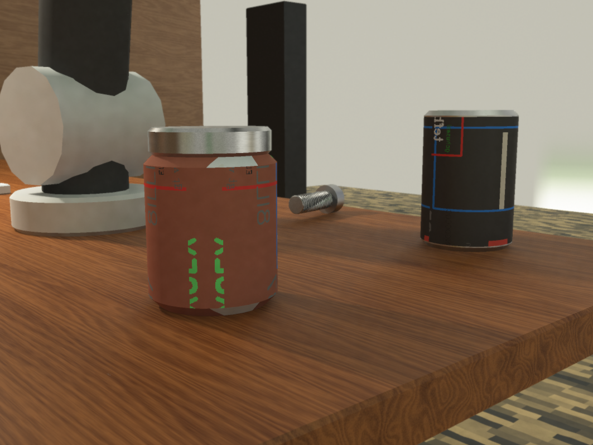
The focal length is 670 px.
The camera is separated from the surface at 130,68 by 457 cm.
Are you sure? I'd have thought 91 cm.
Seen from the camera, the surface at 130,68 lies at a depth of 457 cm.
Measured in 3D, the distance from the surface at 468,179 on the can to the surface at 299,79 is 264 cm.
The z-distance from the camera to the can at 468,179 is 52 cm.
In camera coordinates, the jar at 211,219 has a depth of 35 cm.
